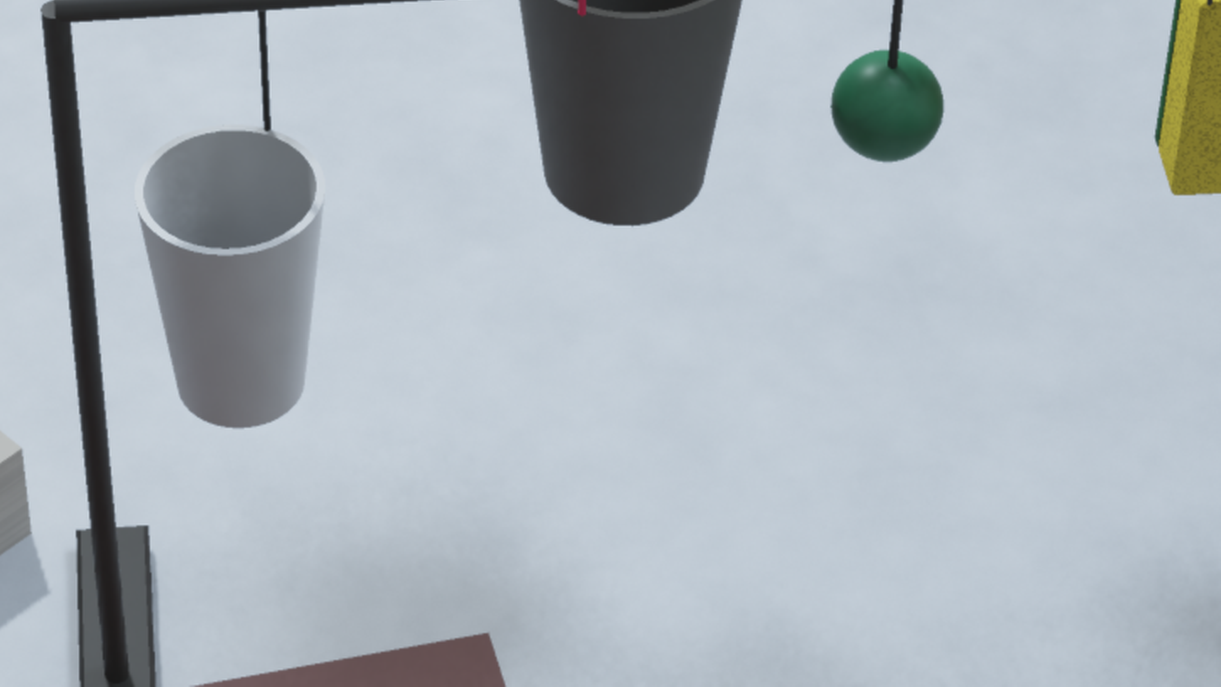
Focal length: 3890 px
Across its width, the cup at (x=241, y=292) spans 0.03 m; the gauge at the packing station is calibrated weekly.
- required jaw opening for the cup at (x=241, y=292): 0.03 m.
